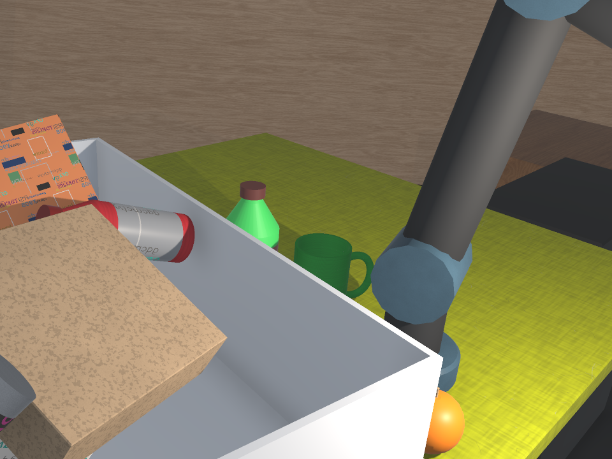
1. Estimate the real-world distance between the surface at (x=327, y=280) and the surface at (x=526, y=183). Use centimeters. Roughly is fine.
99 centimeters
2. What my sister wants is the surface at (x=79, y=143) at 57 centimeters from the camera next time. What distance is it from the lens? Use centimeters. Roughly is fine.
87 centimeters
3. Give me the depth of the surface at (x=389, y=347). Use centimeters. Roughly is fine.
52 centimeters
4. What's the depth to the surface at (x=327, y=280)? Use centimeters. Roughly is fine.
80 centimeters
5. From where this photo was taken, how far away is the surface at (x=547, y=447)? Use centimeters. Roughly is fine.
156 centimeters
